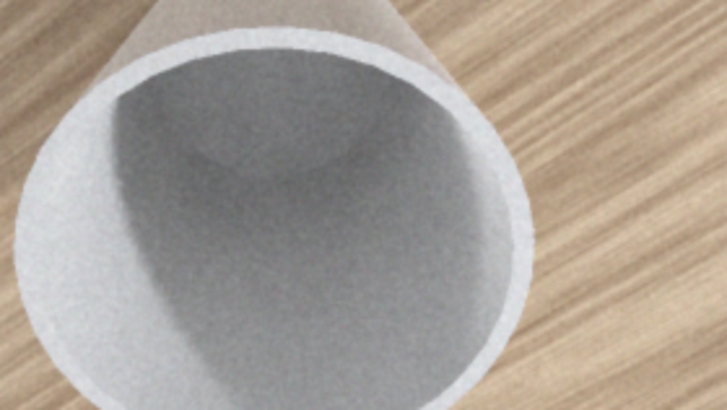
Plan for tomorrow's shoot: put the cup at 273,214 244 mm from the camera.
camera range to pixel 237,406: 196 mm.
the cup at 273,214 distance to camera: 238 mm.
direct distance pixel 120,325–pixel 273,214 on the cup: 54 mm.
